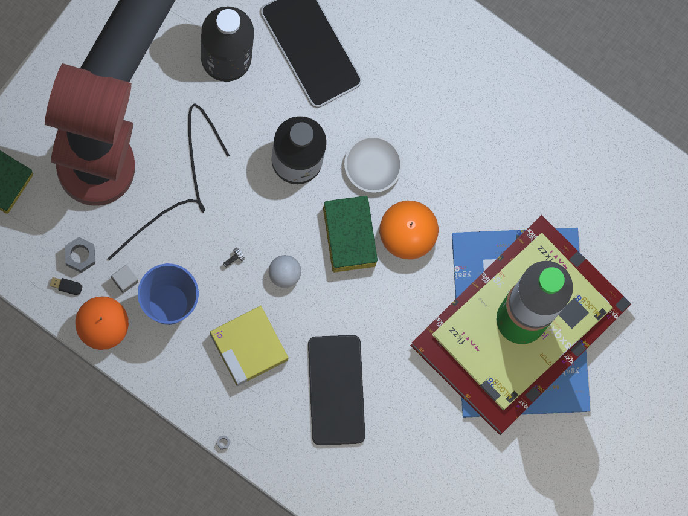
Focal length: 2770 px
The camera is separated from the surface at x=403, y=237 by 3.6 m.
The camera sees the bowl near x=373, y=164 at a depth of 3.7 m.
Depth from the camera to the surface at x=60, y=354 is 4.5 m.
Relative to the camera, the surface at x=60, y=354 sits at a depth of 4.5 m.
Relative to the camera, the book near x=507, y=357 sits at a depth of 3.6 m.
